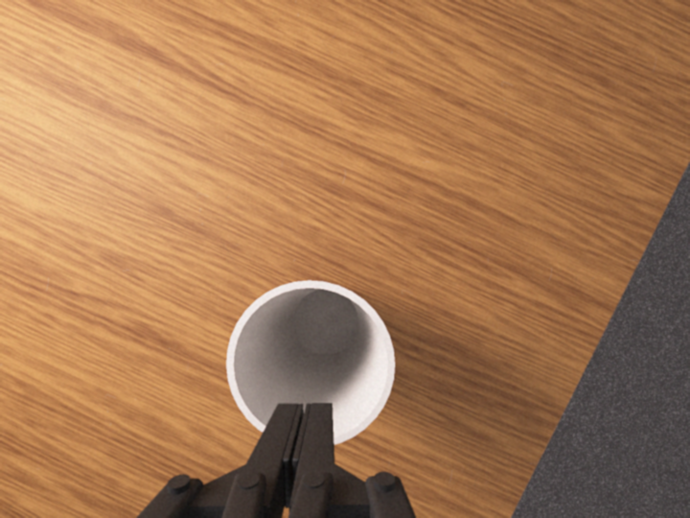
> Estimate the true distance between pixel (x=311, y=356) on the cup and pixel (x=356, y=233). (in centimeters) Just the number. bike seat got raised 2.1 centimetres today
8.8
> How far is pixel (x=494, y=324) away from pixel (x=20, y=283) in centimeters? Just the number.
33.3
